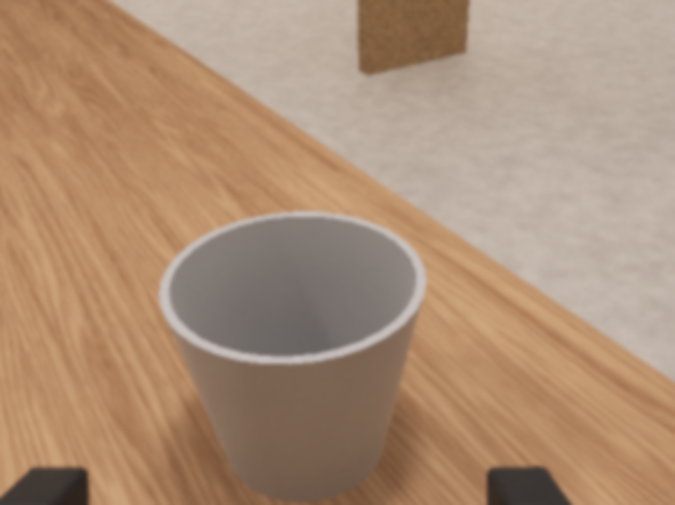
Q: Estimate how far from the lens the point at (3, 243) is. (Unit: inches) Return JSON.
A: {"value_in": 17}
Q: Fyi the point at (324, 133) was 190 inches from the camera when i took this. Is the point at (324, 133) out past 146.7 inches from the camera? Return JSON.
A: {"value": true}
